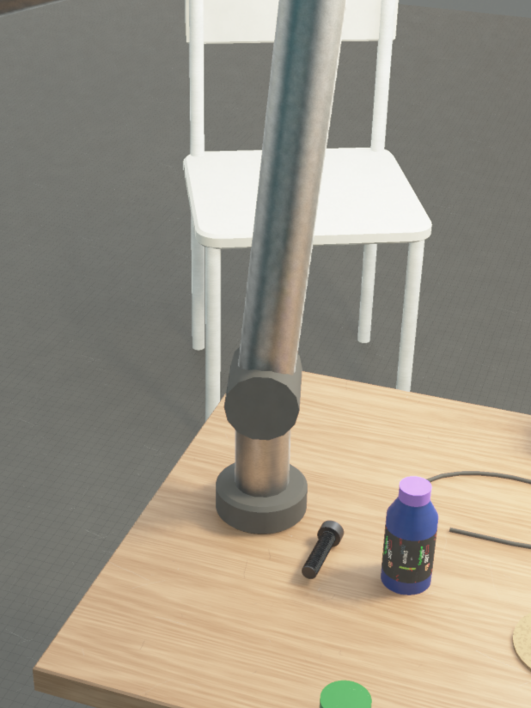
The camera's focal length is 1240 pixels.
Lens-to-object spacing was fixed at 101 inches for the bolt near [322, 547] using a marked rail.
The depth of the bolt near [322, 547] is 101 inches.
